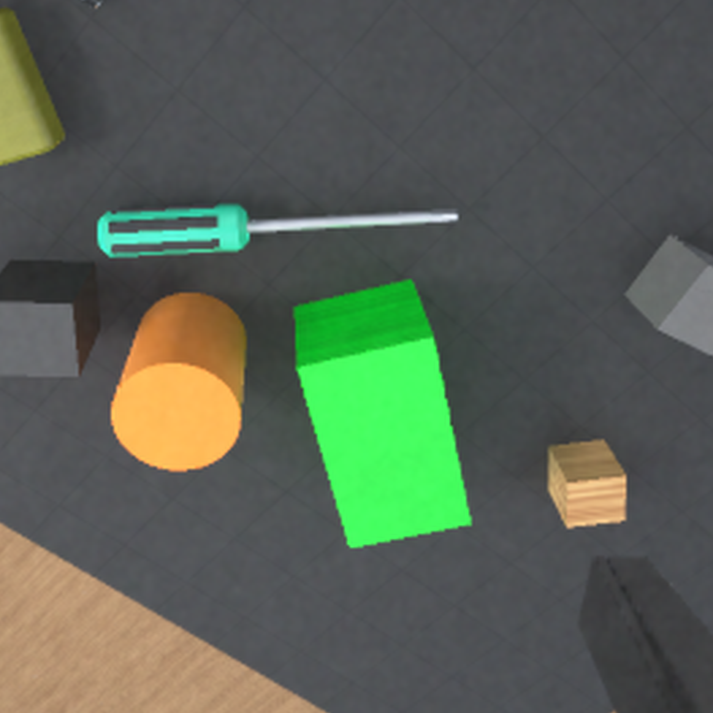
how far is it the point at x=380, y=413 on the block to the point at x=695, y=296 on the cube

Straight-line distance, the point at x=380, y=413 on the block to the point at x=695, y=296 on the cube: 121 mm.

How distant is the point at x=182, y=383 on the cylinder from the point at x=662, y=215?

Straight-line distance, the point at x=182, y=383 on the cylinder to the point at x=662, y=215: 192 mm.

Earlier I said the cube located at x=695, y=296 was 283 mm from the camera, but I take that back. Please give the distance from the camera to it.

The depth of the cube located at x=695, y=296 is 282 mm.

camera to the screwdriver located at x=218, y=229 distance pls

Measured from the camera, the screwdriver located at x=218, y=229 is 263 mm away.

